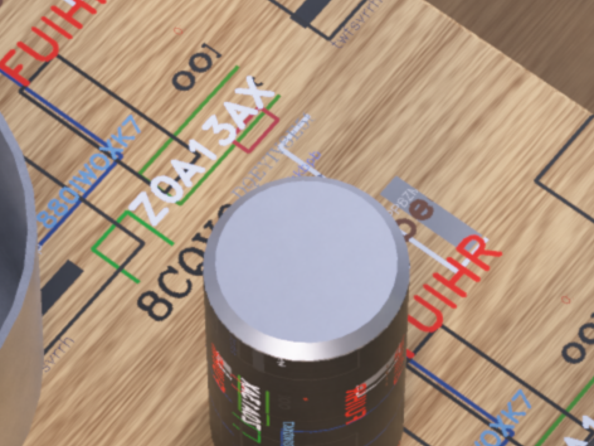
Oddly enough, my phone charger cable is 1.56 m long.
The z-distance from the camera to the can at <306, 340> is 1.47 m.
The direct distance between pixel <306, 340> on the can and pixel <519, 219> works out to 0.18 m.
